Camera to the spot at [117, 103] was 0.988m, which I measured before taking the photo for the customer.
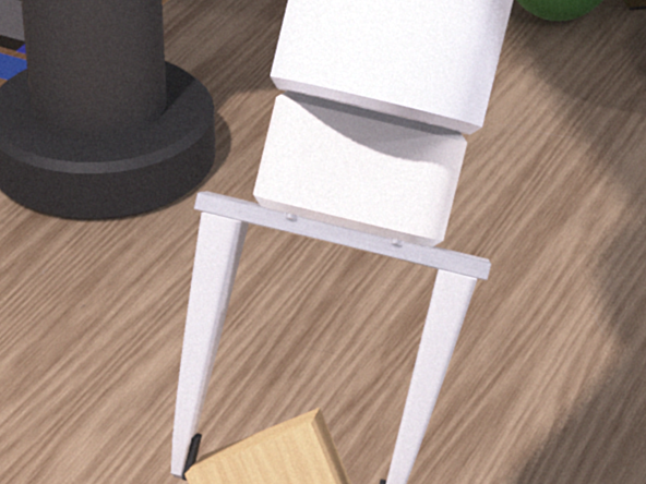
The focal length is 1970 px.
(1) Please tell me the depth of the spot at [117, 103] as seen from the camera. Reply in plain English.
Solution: That's given as 0.988m.
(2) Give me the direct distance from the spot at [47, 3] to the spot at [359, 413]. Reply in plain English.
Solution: 0.257m
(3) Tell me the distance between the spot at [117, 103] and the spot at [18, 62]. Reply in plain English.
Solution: Straight line: 1.705m.
